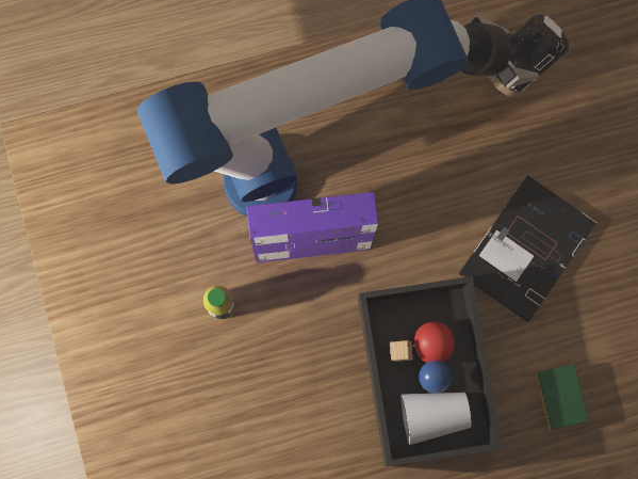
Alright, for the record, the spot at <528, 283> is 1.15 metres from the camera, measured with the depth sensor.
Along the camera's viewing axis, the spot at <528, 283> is 1.15 metres out.
